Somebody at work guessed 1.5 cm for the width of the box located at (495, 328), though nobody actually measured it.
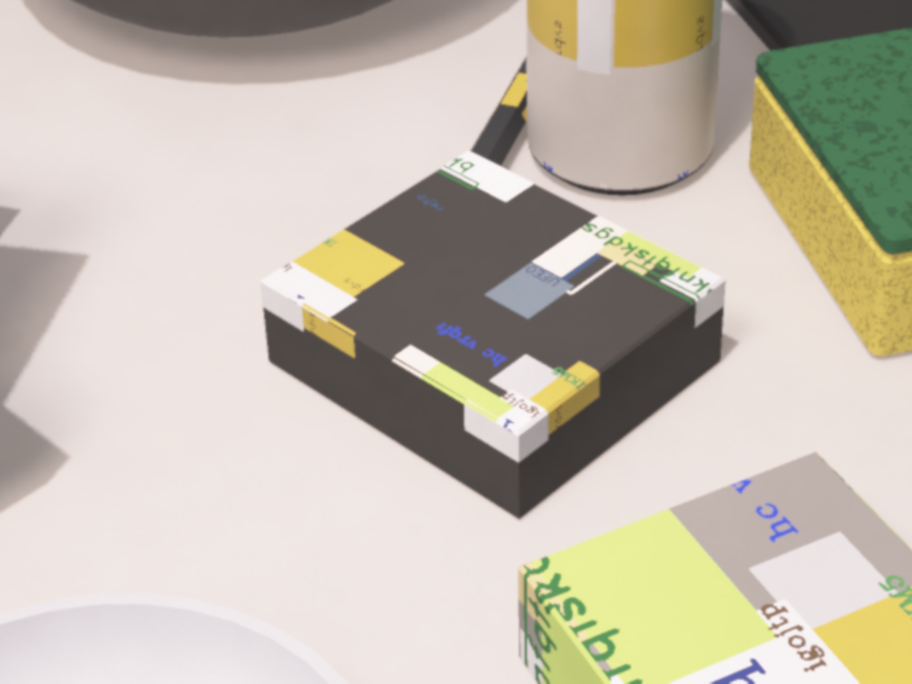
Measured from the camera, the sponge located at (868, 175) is 50.8 cm away.
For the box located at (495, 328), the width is 9 cm.
